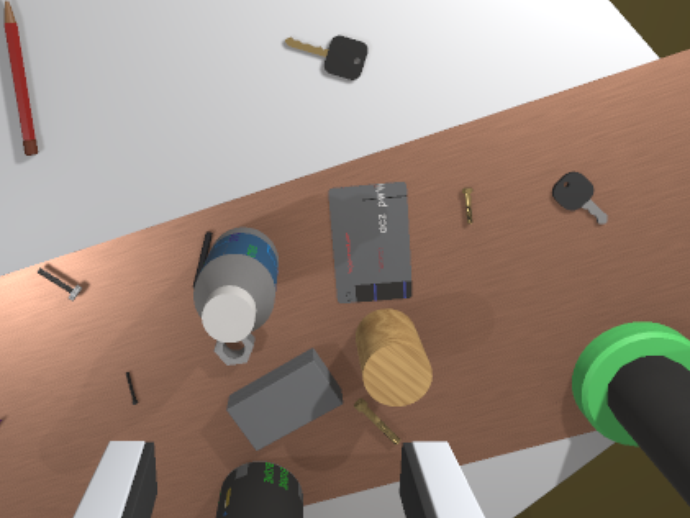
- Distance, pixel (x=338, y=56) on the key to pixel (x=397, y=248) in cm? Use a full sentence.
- The Euclidean distance from pixel (x=338, y=56) on the key to pixel (x=397, y=248) measures 13.9 cm.
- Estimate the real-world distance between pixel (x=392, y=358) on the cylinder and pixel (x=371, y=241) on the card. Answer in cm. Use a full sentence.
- The vector from pixel (x=392, y=358) on the cylinder to pixel (x=371, y=241) on the card has a length of 8.4 cm.
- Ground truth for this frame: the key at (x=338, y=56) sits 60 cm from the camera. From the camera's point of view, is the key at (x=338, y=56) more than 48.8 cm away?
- Yes.
